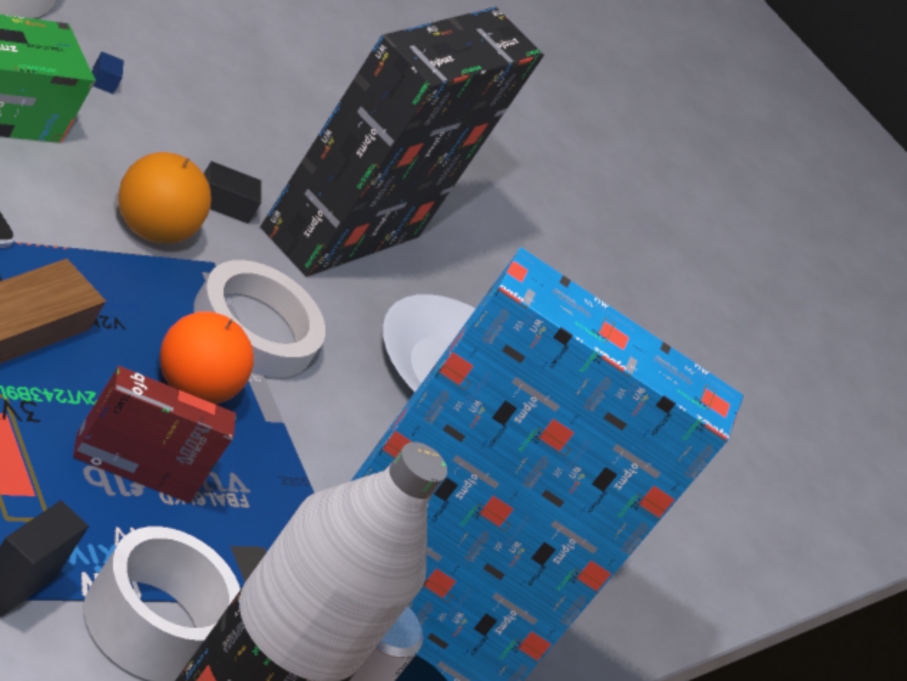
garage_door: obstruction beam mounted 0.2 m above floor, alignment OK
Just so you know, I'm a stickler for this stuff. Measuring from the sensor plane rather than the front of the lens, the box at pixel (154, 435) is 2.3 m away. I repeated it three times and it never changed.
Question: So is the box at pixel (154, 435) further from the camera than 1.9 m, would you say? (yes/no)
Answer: yes

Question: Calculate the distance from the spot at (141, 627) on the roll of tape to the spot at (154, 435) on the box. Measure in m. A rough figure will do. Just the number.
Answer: 0.2

